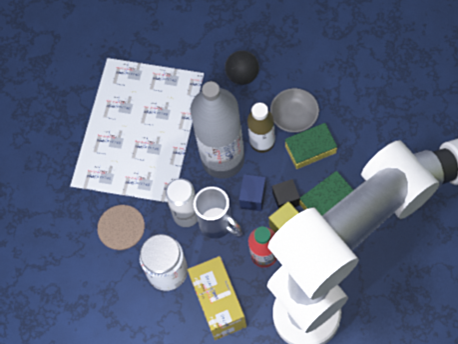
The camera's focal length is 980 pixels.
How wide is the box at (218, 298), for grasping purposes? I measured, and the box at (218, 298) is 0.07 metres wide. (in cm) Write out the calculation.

Physical span = 7.0 cm, as given
So the width is 7.0 cm.
